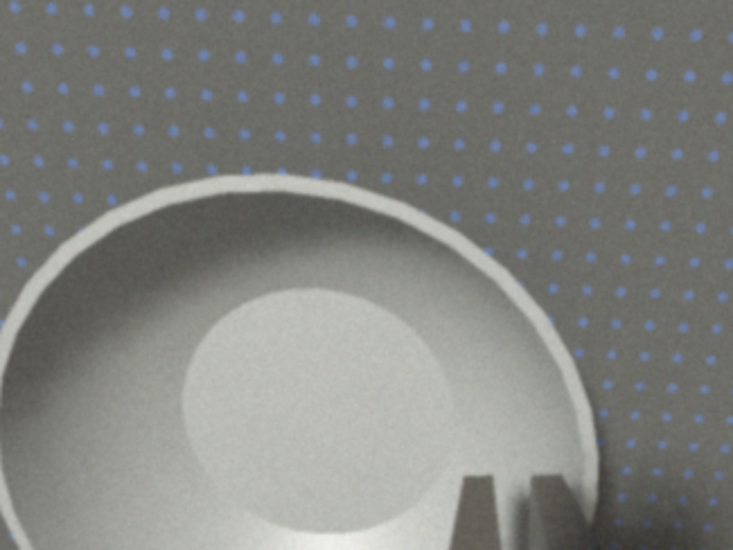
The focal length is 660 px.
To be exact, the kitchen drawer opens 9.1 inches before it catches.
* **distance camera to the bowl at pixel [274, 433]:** 7.2 inches
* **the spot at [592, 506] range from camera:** 5.5 inches
